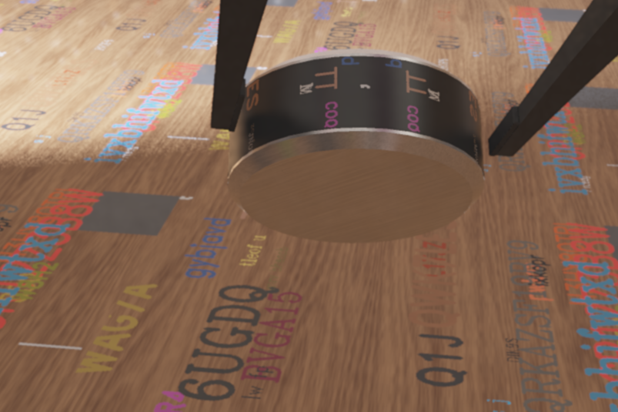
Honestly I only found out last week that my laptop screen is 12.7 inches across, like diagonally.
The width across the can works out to 3.2 inches.
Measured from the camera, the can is 14.1 inches away.
